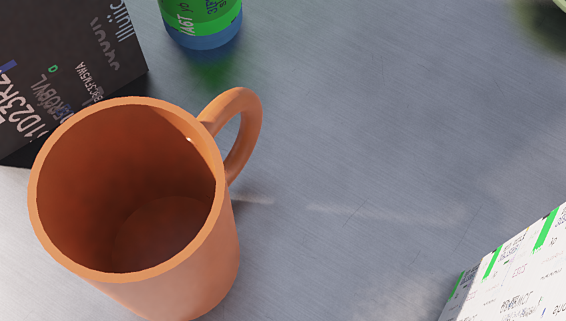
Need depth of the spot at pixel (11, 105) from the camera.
Close to 298 millimeters.
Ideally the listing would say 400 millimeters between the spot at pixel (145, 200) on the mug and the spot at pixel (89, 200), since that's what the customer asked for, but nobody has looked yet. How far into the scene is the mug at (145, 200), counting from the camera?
Roughly 314 millimeters from the viewpoint.
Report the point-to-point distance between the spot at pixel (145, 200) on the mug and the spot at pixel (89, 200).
Looks like 54 millimeters.
